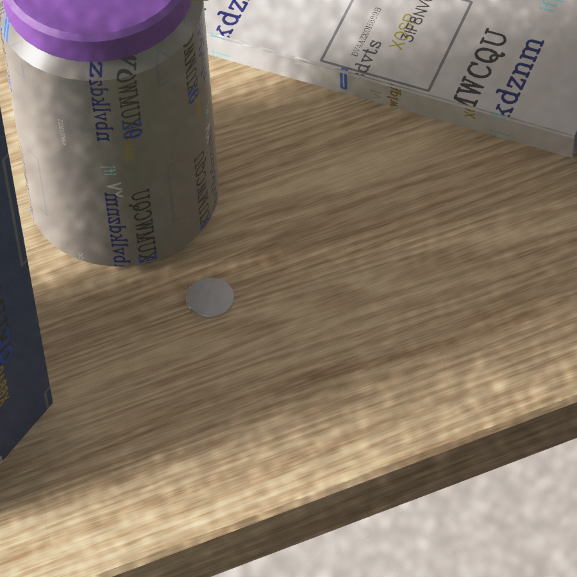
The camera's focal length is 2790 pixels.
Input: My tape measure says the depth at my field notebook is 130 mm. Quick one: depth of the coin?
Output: approx. 1113 mm
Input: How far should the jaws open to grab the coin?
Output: approx. 19 mm
